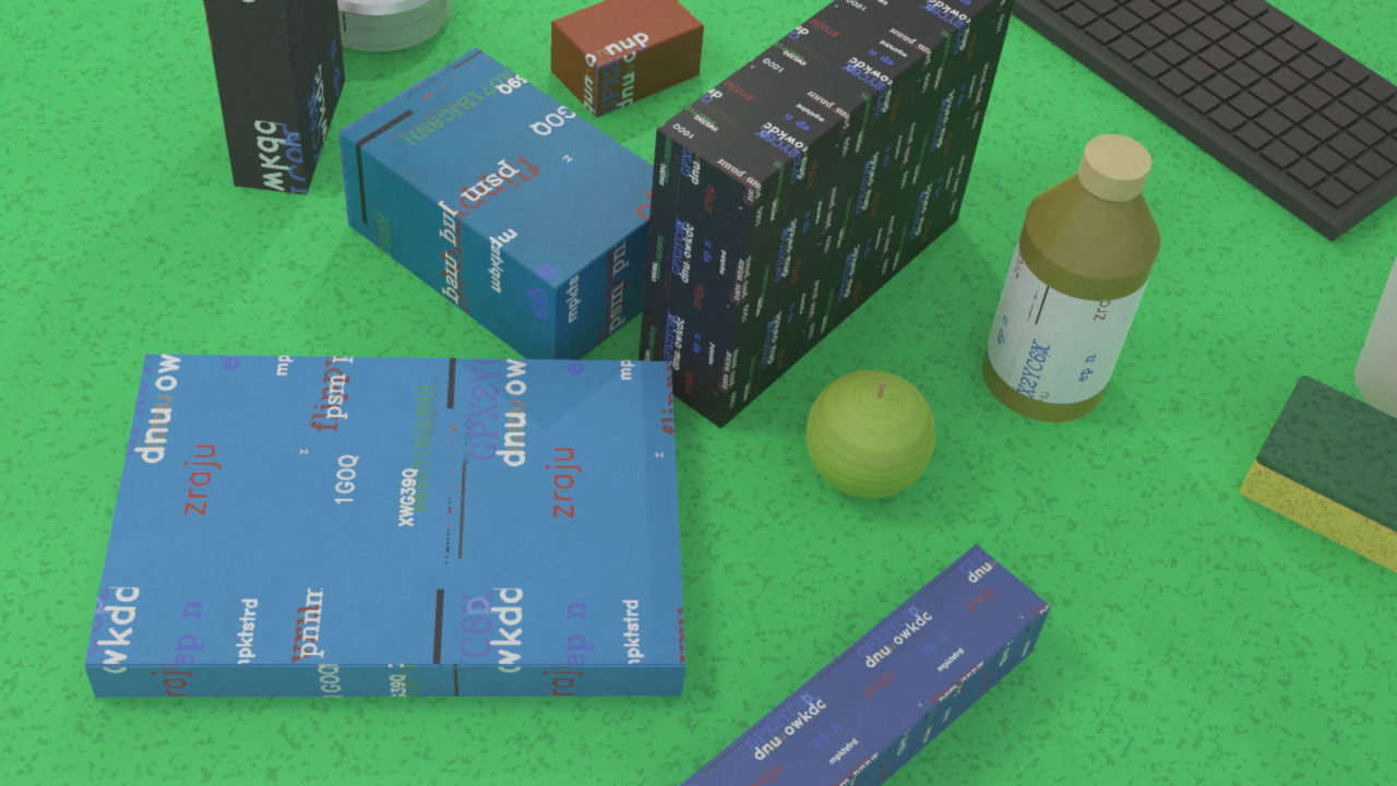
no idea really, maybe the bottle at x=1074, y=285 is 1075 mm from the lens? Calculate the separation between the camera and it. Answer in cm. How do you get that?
Actual span ≈ 6.2 cm
Edge pixels: (1014, 253), (1140, 301)
Span in pixels = √((1140 - 1014)² + (301 - 253)²) = 135 px
Focal length ≈ 1800 px
Distance = focal length × actual span / span in pixels = 1800 × 6.2 / 135 = 82.7 cm
